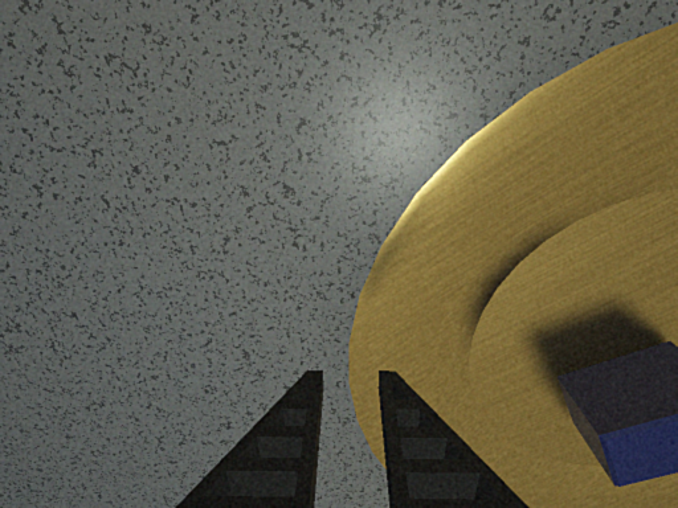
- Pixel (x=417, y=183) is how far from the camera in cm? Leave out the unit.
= 12.6
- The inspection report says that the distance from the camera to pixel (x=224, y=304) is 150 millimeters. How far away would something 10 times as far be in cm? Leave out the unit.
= 150
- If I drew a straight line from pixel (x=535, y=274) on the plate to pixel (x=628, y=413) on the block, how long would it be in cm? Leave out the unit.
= 5.6
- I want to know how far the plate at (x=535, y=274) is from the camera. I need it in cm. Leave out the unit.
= 13.4
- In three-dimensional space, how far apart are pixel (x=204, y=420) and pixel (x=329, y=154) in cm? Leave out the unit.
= 14.2
